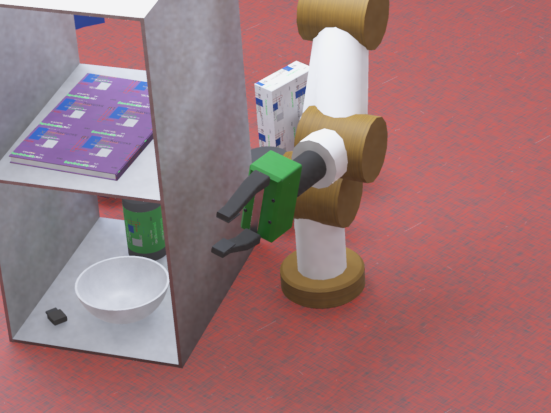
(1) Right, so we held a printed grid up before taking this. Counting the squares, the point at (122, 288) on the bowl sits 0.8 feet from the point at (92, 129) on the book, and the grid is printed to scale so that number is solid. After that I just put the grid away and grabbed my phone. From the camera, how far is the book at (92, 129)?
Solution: Roughly 8.5 feet.
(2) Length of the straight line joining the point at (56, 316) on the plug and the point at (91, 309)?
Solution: Roughly 0.2 feet.
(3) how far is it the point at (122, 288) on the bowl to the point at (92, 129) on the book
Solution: 0.8 feet.
